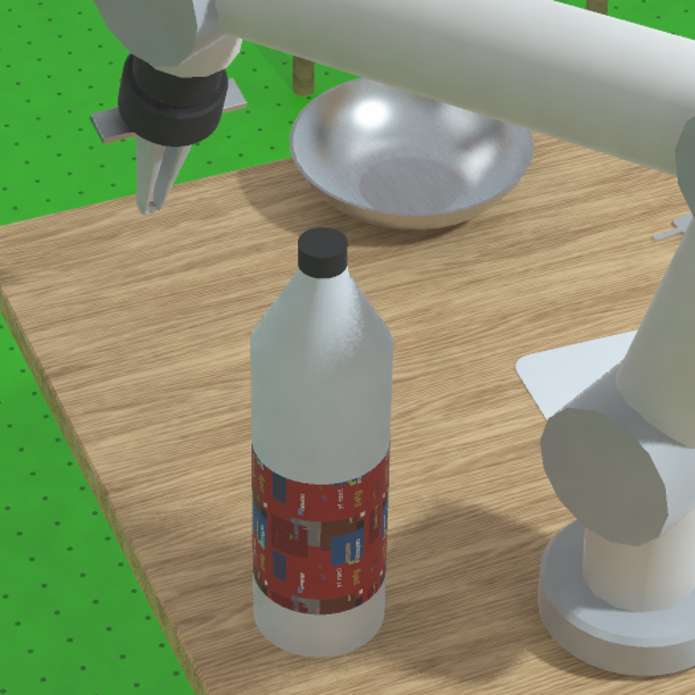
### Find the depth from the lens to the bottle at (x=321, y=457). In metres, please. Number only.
1.71

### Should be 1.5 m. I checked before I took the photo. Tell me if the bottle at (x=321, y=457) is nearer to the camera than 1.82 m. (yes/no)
Yes.

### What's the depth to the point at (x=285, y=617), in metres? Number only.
1.59

